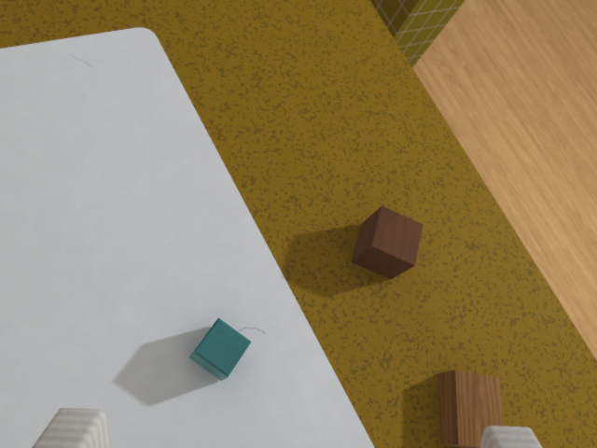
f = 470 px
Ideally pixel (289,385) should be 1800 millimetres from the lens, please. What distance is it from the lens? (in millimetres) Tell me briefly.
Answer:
In camera coordinates, pixel (289,385) has a depth of 306 millimetres.
